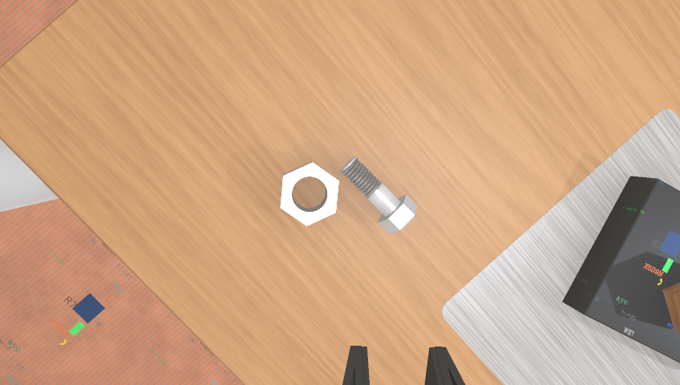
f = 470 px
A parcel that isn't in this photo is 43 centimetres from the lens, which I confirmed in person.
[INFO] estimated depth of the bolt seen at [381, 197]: 33 centimetres
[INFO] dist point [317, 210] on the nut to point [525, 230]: 16 centimetres
